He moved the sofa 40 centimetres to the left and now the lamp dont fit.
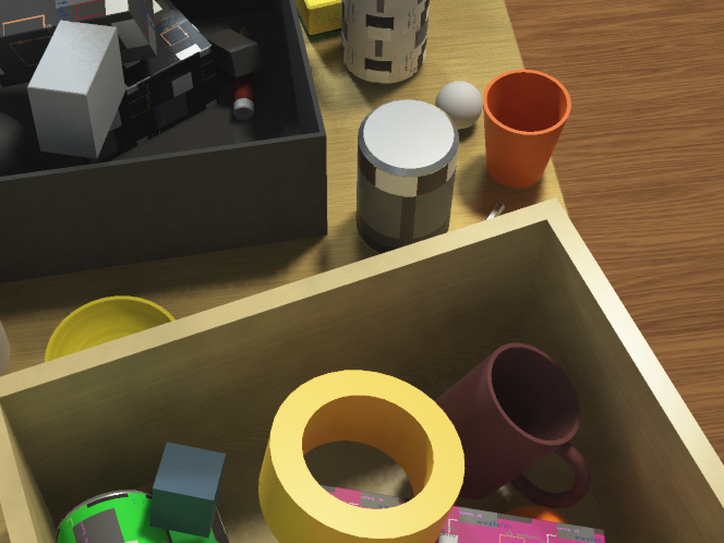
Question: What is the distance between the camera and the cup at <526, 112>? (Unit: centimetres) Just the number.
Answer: 103.7

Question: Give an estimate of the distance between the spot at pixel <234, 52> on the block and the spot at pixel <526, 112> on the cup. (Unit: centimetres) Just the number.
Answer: 24.5

